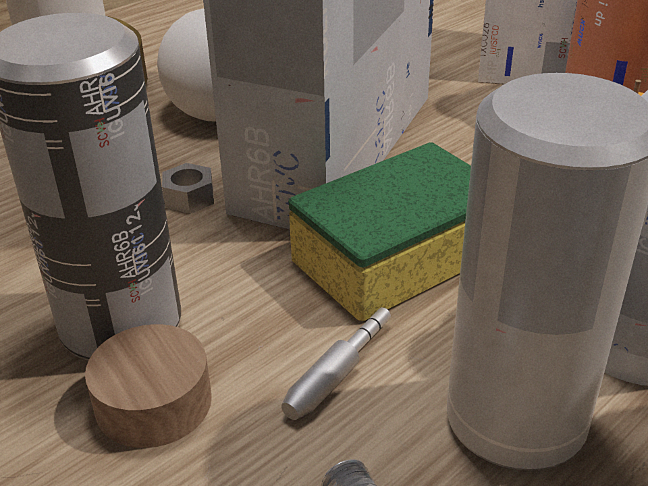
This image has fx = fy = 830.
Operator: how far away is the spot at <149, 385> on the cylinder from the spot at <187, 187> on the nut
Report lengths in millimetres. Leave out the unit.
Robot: 146
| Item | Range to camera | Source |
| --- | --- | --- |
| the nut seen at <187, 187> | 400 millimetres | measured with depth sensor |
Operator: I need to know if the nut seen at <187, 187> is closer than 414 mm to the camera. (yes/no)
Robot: yes
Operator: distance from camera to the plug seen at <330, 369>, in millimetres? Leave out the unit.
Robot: 304
